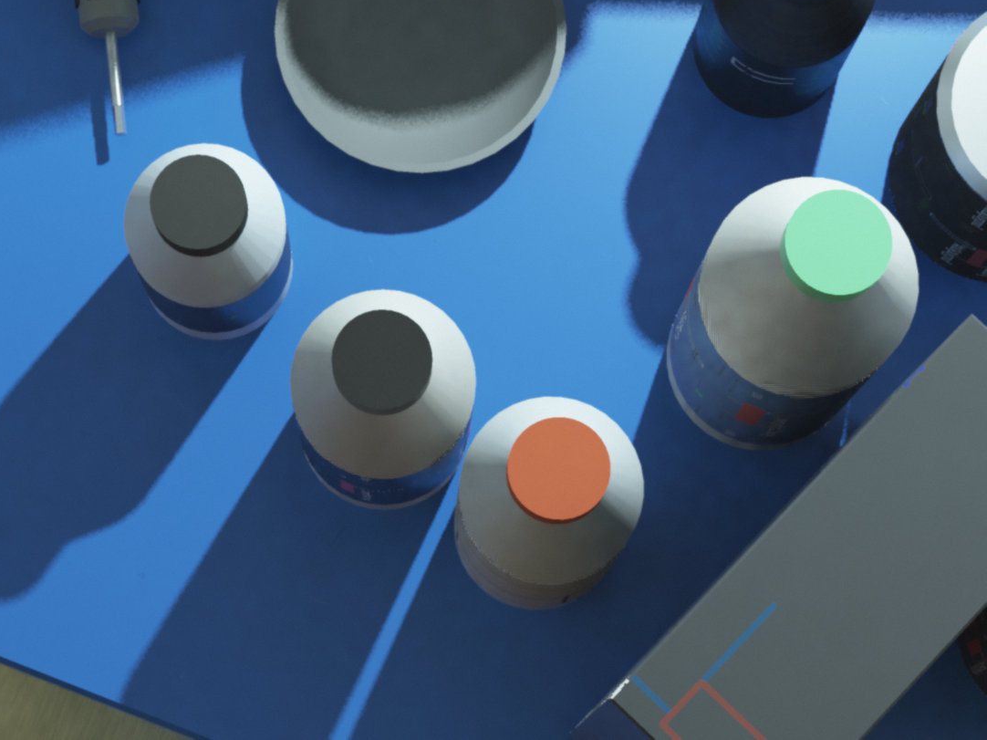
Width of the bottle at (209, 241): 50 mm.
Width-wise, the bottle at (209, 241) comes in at 50 mm.
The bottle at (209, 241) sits 1007 mm from the camera.
